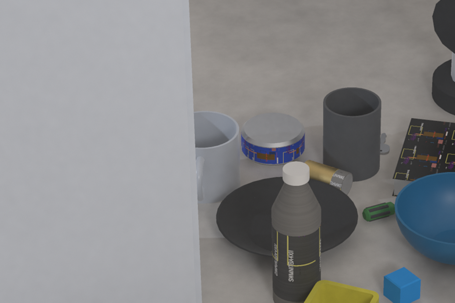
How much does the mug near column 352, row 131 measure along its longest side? 0.4 feet
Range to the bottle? 6.3 feet
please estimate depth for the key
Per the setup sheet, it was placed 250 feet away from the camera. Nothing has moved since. It looks closer to 7.4 feet, so I'd double-check that 250 feet.
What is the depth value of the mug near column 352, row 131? 7.1 feet
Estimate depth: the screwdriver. 6.9 feet
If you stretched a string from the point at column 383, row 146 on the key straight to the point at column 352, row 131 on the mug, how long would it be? 0.4 feet
